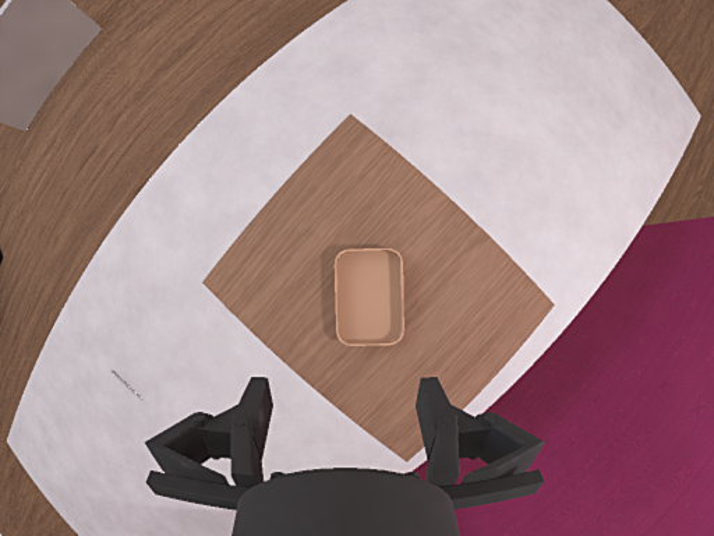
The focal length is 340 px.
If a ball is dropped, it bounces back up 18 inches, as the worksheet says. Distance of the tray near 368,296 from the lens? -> About 17.1 inches.
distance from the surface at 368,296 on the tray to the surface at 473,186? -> About 8 inches.
